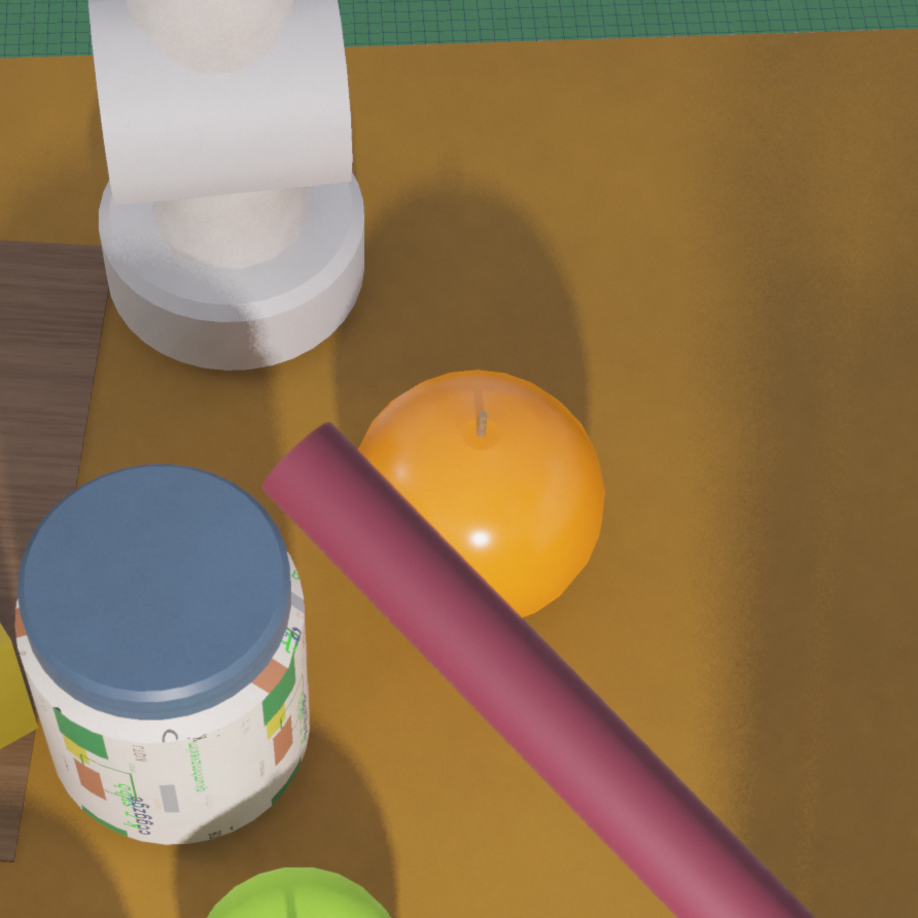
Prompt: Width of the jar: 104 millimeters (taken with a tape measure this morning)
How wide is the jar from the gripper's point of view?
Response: 104 millimeters

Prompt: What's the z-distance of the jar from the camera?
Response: 748 millimeters

